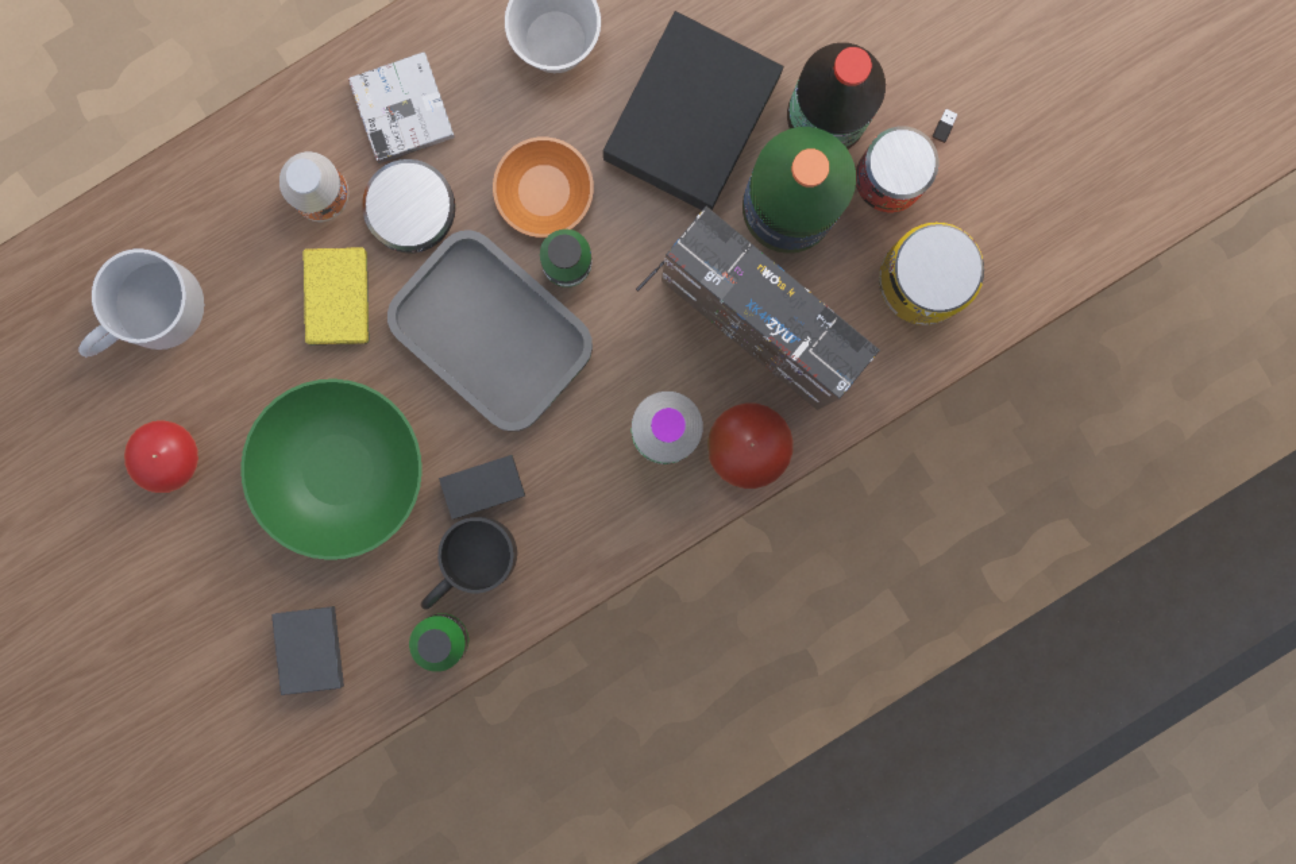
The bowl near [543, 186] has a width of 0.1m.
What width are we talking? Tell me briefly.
0.1m wide.
